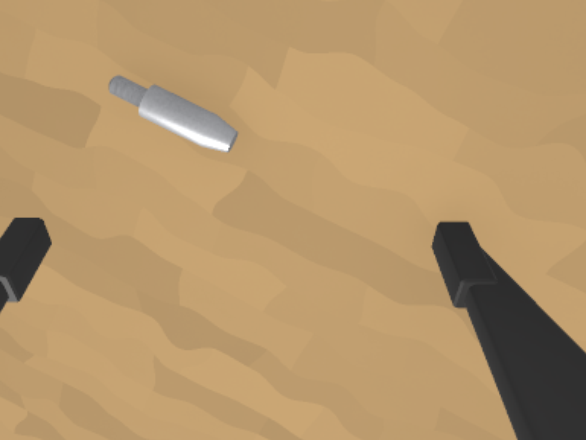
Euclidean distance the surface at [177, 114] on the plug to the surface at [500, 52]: 7.8 cm
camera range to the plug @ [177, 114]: 11.7 cm
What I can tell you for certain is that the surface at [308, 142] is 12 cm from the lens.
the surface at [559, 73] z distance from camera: 10.2 cm
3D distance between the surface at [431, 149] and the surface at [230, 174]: 5.3 cm
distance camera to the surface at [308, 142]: 12 cm
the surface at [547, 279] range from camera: 12.5 cm
